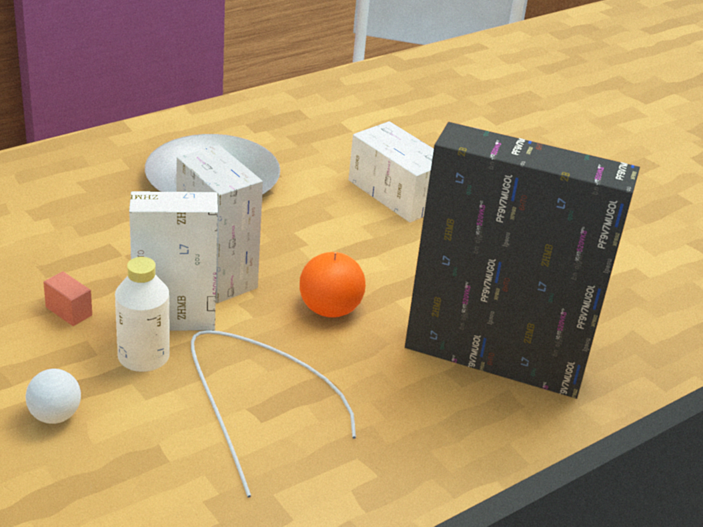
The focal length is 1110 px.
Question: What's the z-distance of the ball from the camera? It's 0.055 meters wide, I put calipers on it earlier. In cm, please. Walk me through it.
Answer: Physical size = 5.5 cm (from the question)
Endpoints: (25, 396), (80, 396)
Size in pixels = 80 - 25 = 55 px
Depth = focal length · physical size / size in pixels = 1110 · 5.5 / 55 = 111.0 cm
